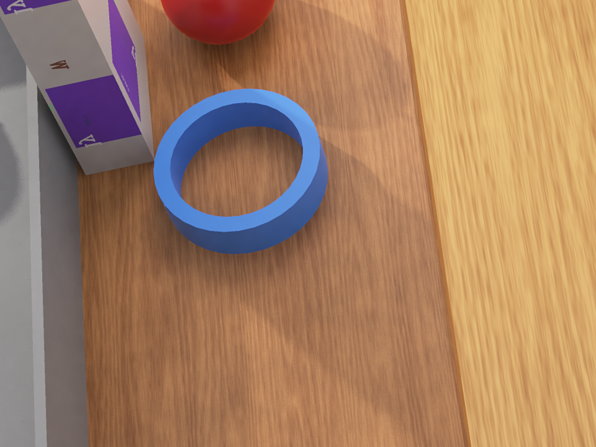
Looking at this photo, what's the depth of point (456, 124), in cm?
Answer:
184.7 cm
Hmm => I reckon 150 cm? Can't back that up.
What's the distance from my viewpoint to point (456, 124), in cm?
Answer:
184.7 cm
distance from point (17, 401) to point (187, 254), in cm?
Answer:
12.4 cm
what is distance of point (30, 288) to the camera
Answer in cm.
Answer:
107.1 cm
